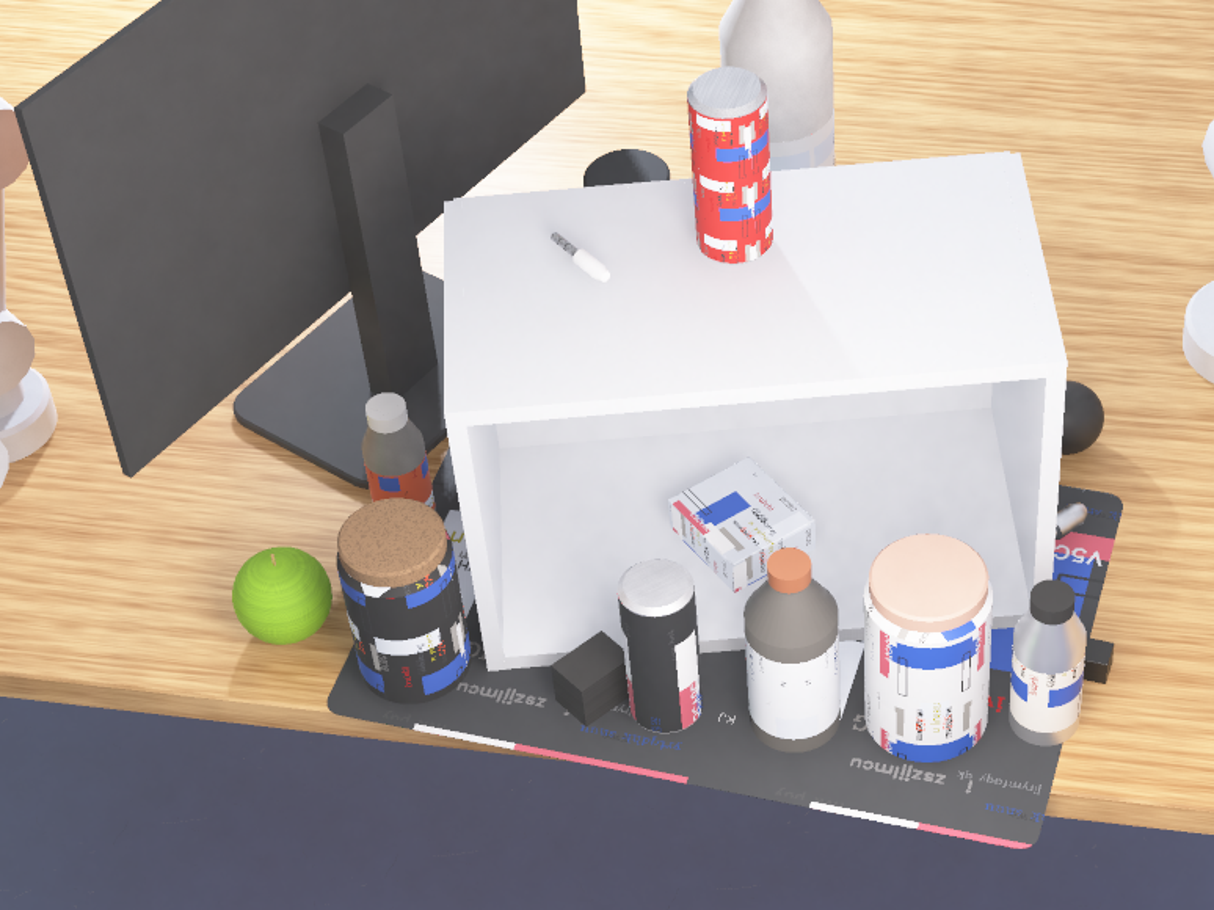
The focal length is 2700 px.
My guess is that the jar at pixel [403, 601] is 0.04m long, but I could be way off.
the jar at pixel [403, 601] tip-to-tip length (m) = 0.15
